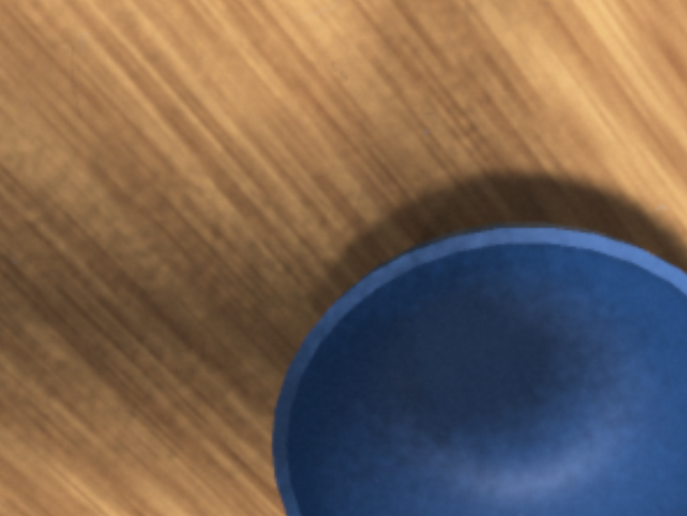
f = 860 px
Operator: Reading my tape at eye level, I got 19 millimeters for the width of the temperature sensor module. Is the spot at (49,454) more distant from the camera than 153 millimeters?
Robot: yes
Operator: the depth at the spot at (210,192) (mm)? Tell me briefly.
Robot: About 194 millimeters from the camera.
